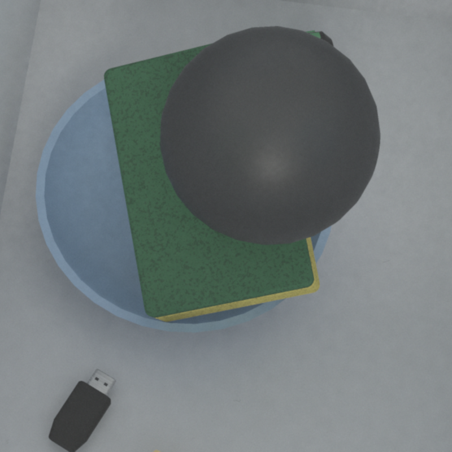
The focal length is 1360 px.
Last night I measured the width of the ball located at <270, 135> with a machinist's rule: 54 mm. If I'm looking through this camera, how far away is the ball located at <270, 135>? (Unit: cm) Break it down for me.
Physical size ≈ 5.4 cm (given)
Edge pixels: (169, 91), (370, 180)
Size in the image = √((370 − 169)² + (180 − 91)²) = 220 px
Depth = focal length × physical size / size in the image = 1360 × 5.4 / 220 = 33.4 cm
